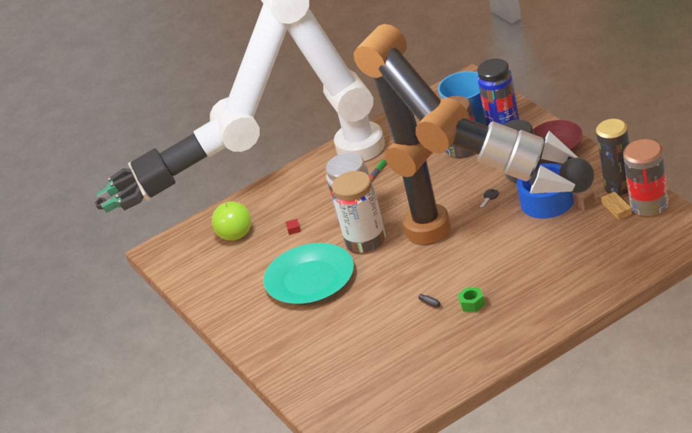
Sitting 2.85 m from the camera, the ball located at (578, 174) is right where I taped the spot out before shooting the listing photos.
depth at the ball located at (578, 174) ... 2.85 m
